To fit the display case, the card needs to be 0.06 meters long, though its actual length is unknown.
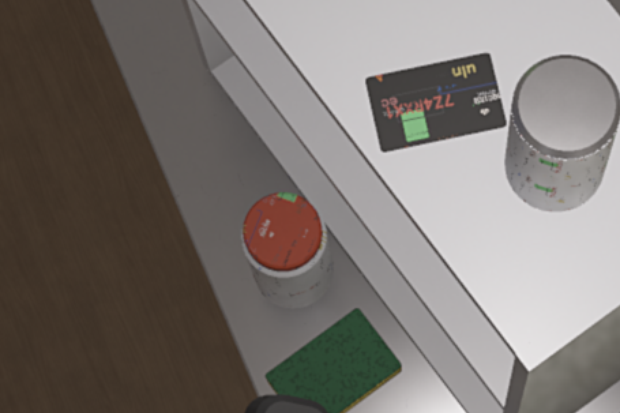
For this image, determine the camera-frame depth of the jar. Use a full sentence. The camera is separated from the jar by 1.51 meters.
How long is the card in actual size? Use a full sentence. The longest visible dimension of the card is 0.09 meters.
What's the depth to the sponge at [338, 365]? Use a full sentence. The range from the camera to the sponge at [338, 365] is 1.61 meters.
